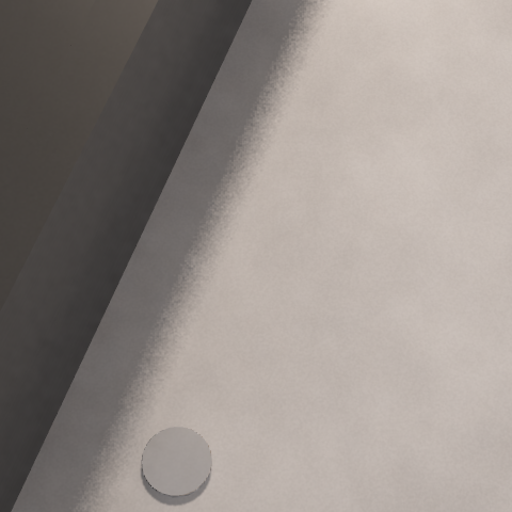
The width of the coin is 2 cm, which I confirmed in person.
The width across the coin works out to 2 cm.
